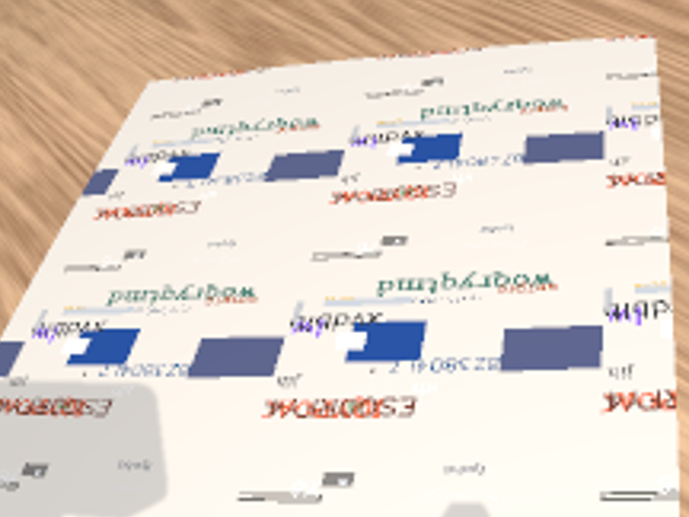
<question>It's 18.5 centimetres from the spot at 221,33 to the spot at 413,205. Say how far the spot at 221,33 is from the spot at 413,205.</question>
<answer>18.5 centimetres.</answer>
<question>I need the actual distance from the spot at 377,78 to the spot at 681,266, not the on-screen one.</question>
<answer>17.1 centimetres.</answer>
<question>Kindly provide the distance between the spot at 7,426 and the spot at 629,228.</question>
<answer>21 centimetres.</answer>
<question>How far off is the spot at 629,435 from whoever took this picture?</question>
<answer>26.7 centimetres.</answer>
